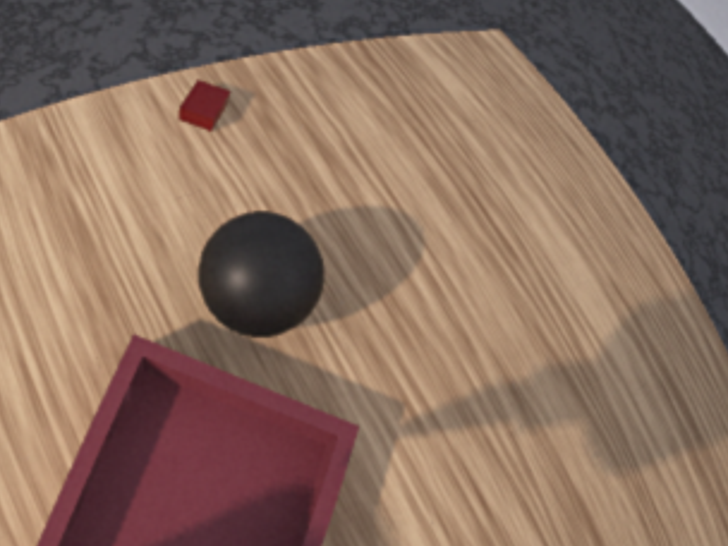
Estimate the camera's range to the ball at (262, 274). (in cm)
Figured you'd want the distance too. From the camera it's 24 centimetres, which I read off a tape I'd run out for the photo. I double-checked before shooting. 24 centimetres
